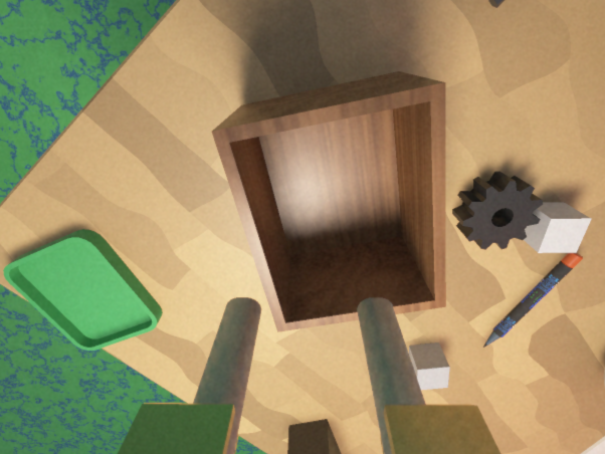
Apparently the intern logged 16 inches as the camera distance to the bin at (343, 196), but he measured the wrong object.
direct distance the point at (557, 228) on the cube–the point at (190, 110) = 10.3 inches
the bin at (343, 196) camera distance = 9.6 inches
